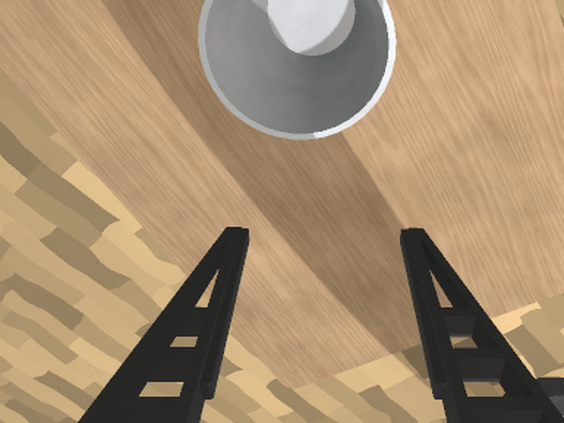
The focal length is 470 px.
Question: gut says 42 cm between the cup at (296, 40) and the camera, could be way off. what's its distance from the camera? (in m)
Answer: approximately 0.283 metres

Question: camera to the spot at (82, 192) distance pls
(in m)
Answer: approximately 0.375 metres

